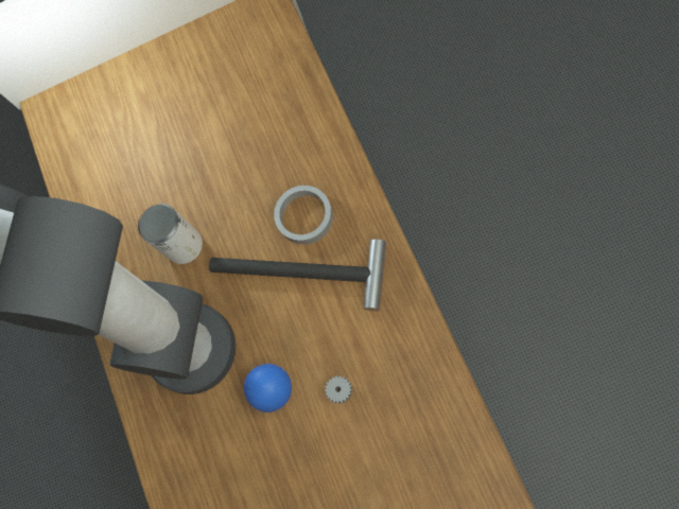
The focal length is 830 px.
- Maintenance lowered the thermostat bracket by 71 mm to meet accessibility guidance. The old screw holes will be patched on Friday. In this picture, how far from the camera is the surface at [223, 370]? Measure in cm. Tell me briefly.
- About 128.6 centimetres.
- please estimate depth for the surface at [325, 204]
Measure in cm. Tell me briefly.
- 134.2 centimetres from the camera.
